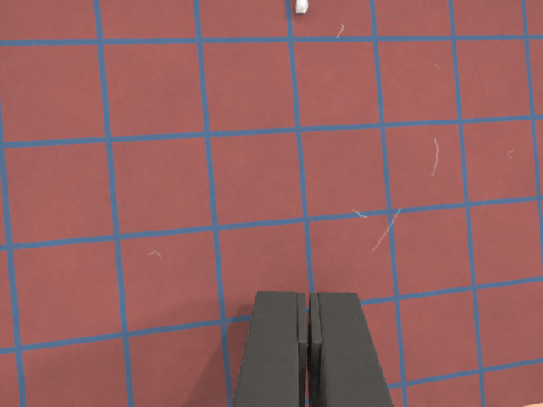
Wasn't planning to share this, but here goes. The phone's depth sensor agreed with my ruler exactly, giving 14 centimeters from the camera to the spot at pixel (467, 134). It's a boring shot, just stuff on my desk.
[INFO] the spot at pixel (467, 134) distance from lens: 14 centimeters
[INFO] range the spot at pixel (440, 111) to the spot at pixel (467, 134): 1.1 centimeters
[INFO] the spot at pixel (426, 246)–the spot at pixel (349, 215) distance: 2.6 centimeters
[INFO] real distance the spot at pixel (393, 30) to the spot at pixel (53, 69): 9.3 centimeters
